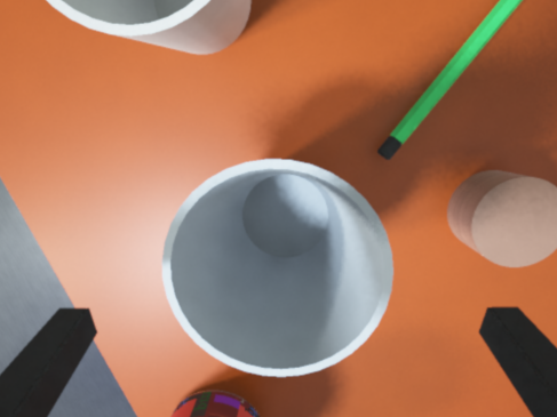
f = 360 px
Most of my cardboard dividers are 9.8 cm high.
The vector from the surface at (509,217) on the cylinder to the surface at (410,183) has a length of 5.1 cm.
